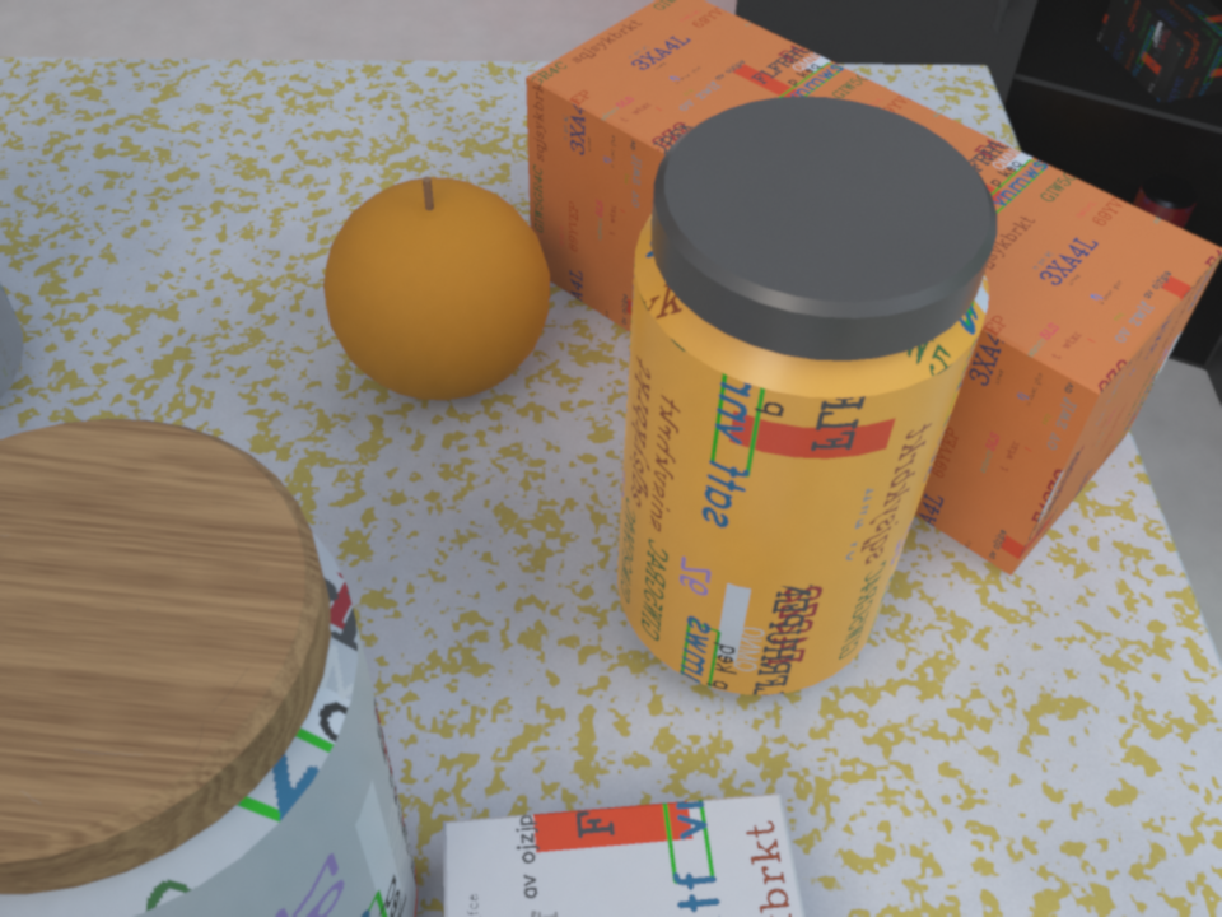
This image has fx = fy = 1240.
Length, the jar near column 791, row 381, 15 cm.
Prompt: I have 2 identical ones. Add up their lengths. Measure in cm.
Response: 30 cm

